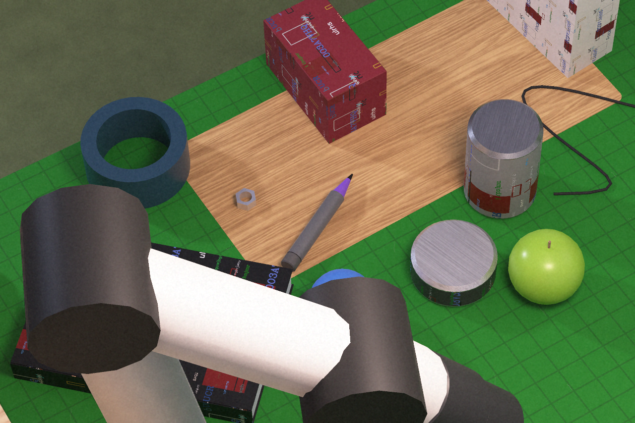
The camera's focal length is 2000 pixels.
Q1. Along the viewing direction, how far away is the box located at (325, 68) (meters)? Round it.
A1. approx. 2 m

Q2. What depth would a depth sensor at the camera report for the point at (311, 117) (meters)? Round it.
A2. approx. 2.1 m

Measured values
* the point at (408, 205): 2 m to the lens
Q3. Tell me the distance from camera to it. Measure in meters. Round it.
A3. 2 m

